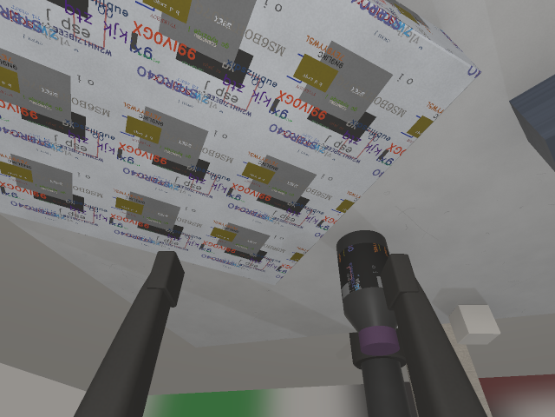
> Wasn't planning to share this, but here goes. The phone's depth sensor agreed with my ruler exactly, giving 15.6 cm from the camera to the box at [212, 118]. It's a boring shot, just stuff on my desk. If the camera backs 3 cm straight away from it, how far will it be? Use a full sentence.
Going by the figure you gave, it's 18.6 cm.
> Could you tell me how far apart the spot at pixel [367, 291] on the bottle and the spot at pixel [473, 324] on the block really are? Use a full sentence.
Measured point to point, the spot at pixel [367, 291] on the bottle and the spot at pixel [473, 324] on the block are 22.4 cm apart.
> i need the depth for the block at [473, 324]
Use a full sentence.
In camera coordinates, the block at [473, 324] has a depth of 38.4 cm.
